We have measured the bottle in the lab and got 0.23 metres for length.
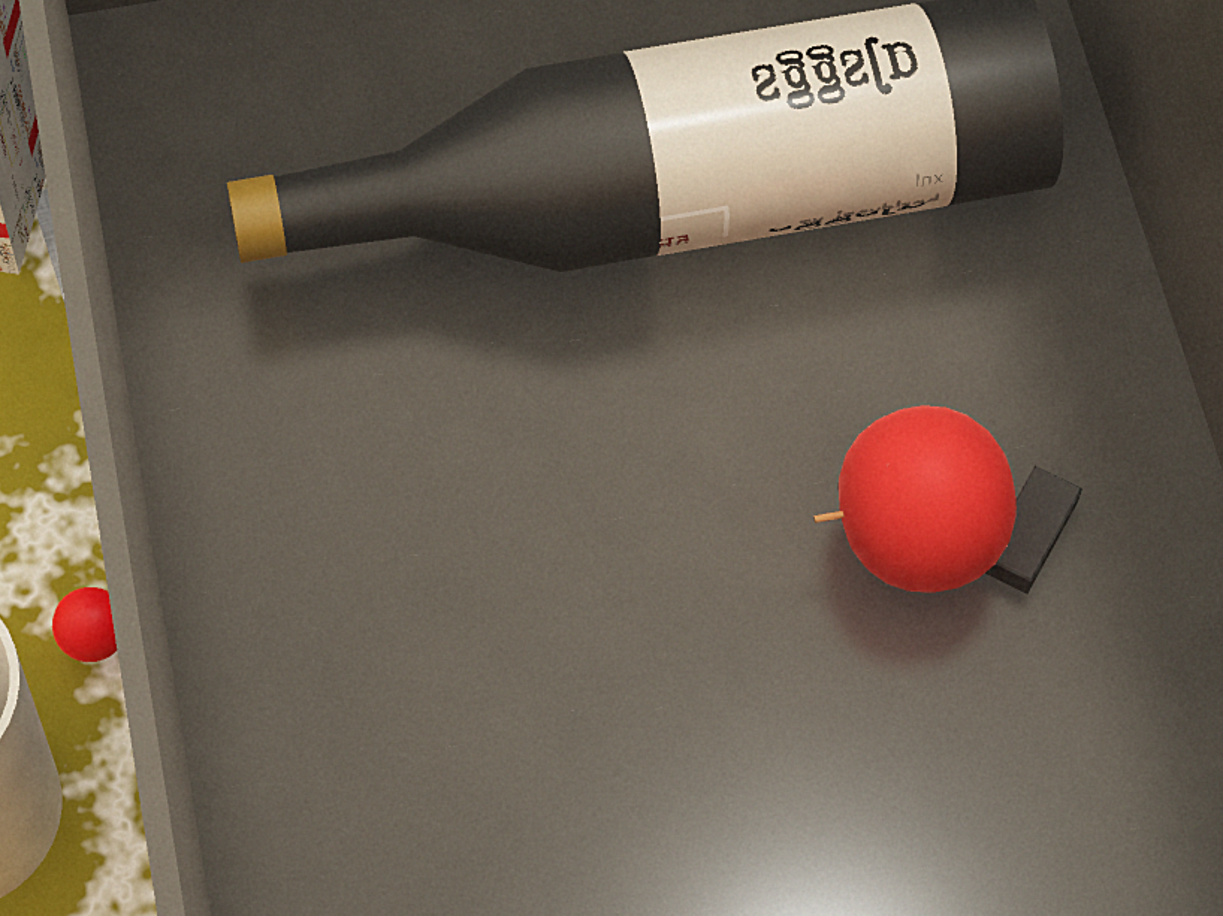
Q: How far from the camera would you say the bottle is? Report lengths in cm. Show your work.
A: Actual span ≈ 23.0 cm, as given
Endpoints: (233, 222), (1057, 83)
Apparent span = √((1057 - 233)² + (222 - 83)²) = 836 px
Focal length ≈ 3330 px
Distance from the camera = focal length × actual span / apparent span = 3330 × 23.0 / 836 = 91.6 cm
